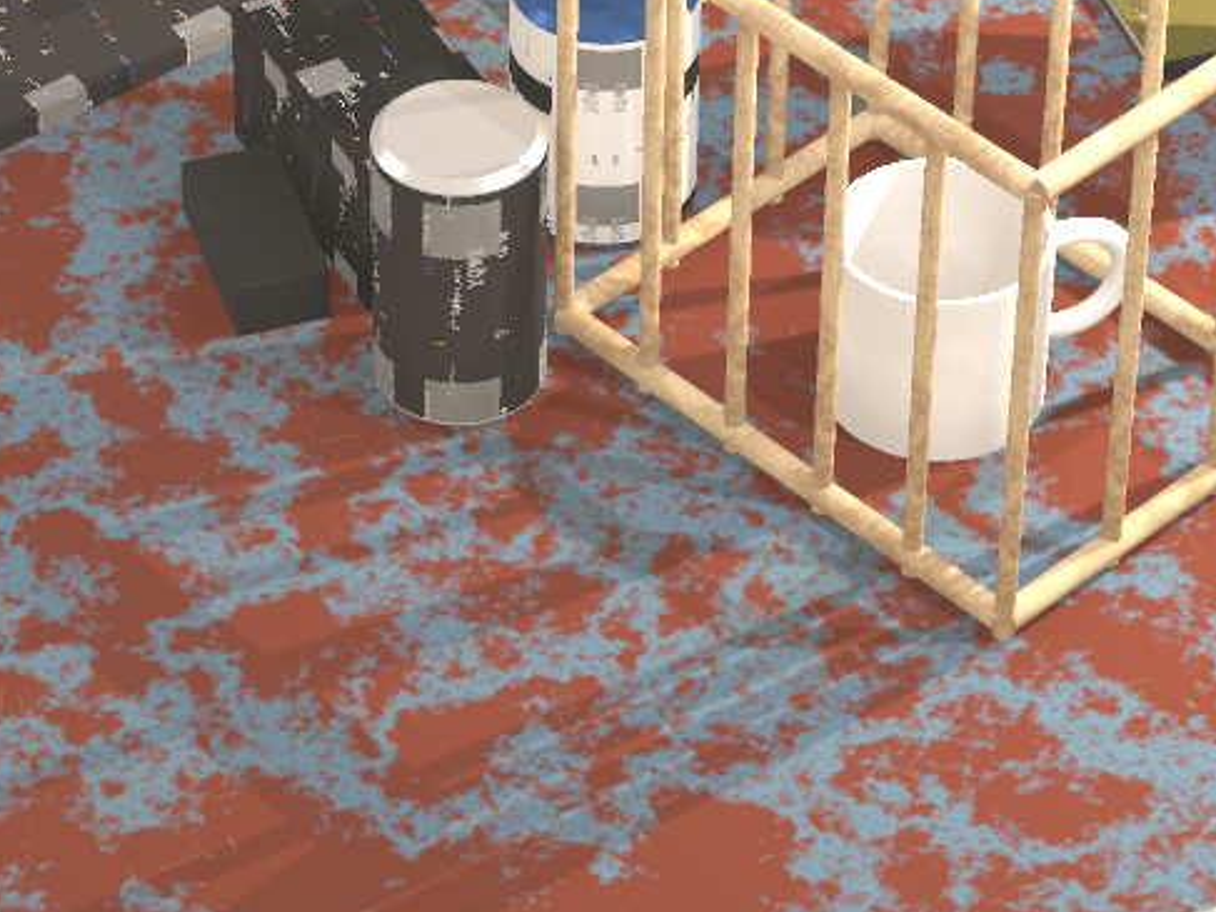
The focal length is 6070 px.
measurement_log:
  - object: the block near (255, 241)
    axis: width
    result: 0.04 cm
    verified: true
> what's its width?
That 0.04 cm doesn't fit this picture. I'd estimate 0.04 metres.
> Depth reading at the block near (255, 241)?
2.35 metres
